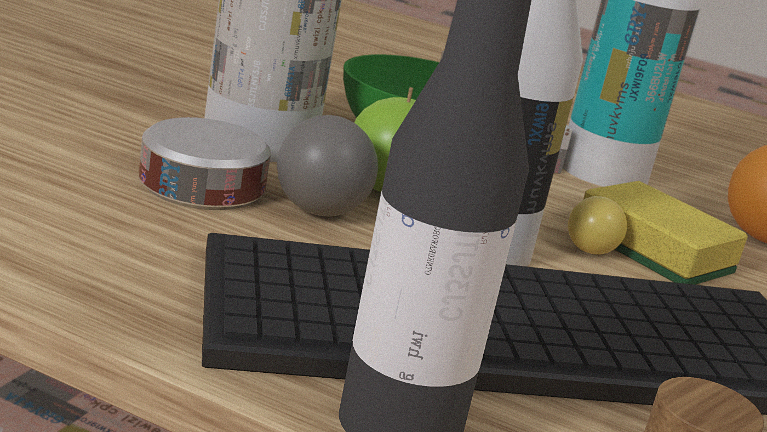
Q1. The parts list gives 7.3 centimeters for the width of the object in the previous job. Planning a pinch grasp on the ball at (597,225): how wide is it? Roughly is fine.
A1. roughly 4 centimeters

